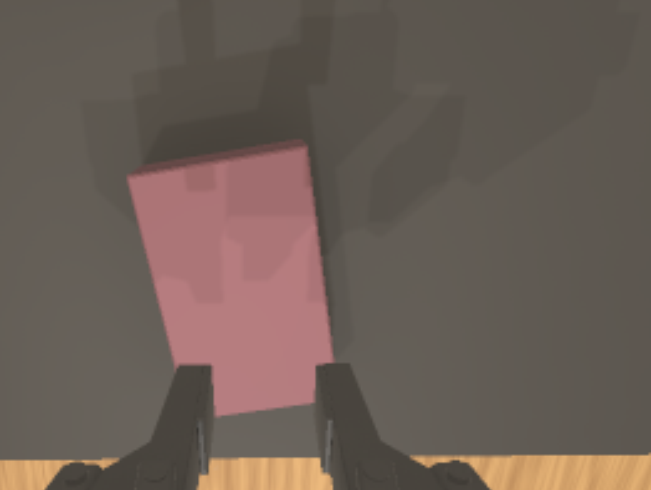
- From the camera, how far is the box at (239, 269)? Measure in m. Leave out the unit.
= 0.159
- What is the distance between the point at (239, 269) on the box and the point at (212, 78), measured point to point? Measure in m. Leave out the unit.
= 0.064
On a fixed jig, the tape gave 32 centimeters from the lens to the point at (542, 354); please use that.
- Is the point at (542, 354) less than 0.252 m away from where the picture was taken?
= no
